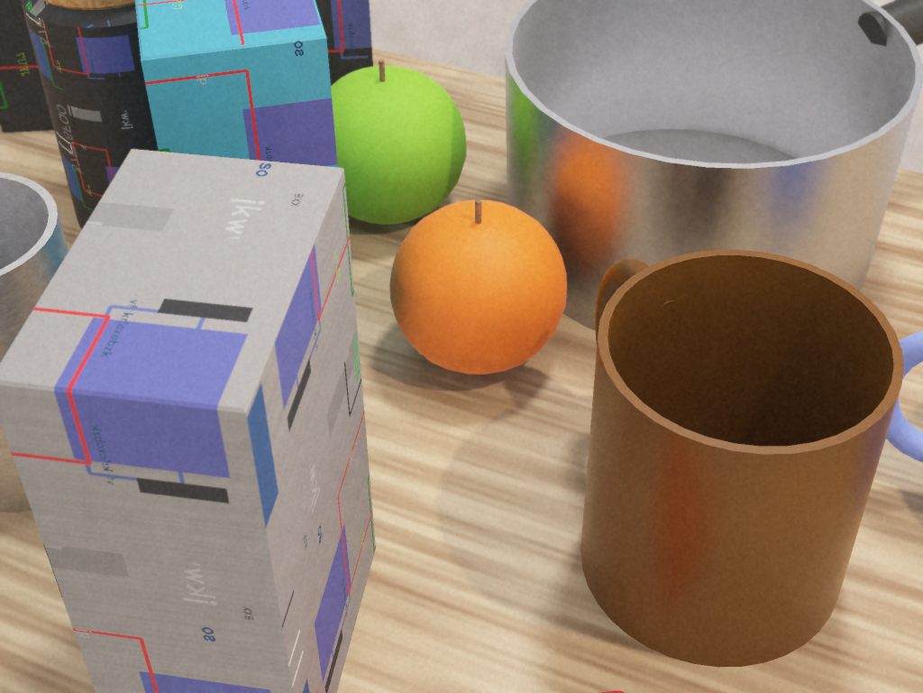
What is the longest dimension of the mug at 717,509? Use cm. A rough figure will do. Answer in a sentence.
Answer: The span of the mug at 717,509 along its longest direction is 14 cm.
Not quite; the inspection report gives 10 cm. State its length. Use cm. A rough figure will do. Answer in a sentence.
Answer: The true length of the mug at 717,509, not its pixel size, is 10 cm.
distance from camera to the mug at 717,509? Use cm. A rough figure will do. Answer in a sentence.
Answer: Relative to the camera, the mug at 717,509 sits at a depth of 28 cm.
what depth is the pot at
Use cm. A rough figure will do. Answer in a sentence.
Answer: Seen from the camera, the pot lies at a depth of 48 cm.
